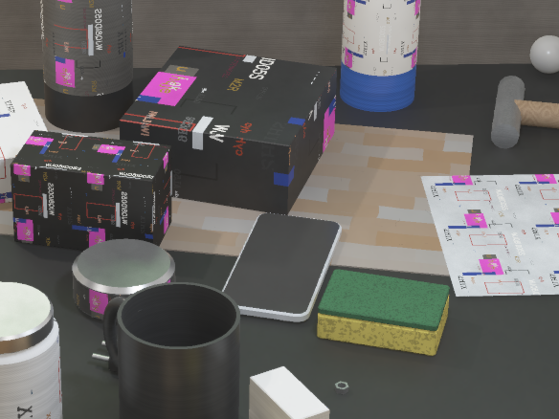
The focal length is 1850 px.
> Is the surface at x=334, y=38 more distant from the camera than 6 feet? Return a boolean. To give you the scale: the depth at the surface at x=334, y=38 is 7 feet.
True
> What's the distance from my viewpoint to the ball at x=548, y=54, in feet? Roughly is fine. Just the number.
6
